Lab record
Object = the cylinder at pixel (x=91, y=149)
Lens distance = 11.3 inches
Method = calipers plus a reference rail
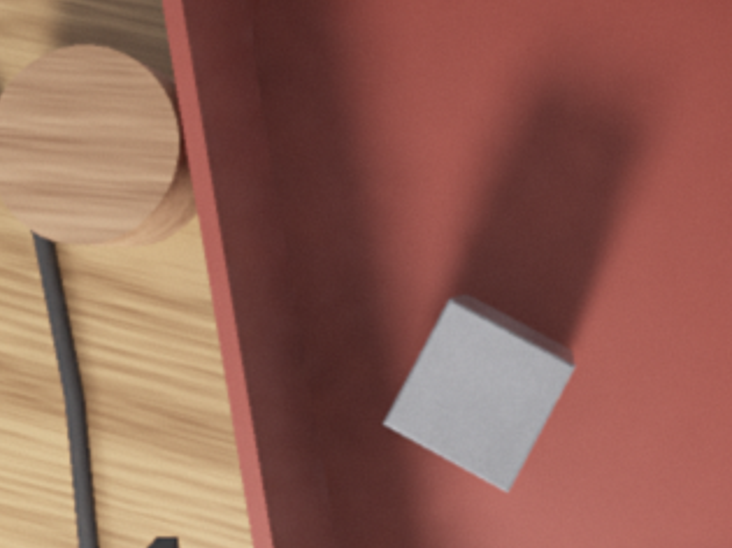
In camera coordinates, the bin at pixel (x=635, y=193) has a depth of 11.5 inches.
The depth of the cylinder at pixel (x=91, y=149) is 11.3 inches.
